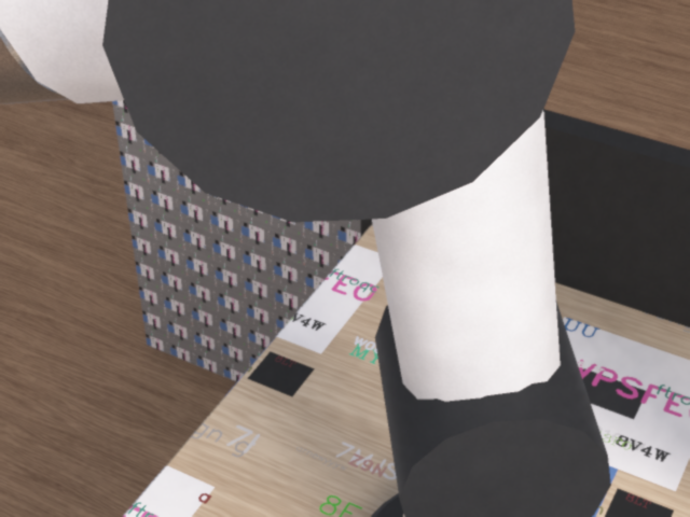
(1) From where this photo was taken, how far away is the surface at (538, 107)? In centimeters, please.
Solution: about 24.8 centimeters
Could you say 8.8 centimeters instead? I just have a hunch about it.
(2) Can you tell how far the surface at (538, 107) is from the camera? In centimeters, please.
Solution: about 24.8 centimeters
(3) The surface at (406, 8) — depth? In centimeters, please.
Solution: about 23 centimeters
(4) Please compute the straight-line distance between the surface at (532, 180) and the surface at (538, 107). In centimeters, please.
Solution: about 19.3 centimeters
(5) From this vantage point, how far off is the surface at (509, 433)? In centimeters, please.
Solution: about 49 centimeters
